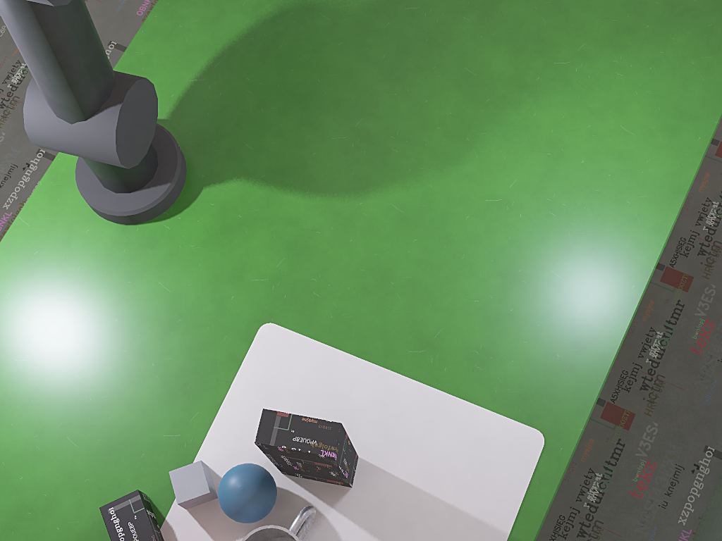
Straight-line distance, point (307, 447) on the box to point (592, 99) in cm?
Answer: 61.6 cm
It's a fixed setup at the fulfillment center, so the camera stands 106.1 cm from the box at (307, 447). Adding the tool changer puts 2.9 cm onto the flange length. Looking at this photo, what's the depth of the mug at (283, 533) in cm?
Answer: 116.3 cm
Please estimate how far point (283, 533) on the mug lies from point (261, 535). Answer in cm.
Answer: 2.5 cm
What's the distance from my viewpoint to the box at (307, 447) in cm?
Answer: 106.1 cm
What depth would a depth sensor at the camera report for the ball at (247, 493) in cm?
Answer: 115.8 cm
